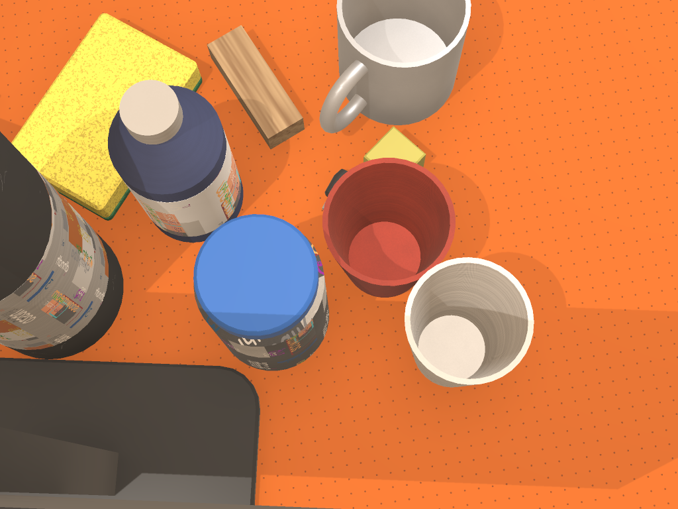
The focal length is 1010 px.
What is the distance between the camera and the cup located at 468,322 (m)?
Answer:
0.623 m
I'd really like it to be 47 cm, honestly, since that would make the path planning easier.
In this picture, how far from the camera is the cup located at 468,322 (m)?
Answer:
0.623 m
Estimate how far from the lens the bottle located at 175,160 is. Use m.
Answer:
0.528 m
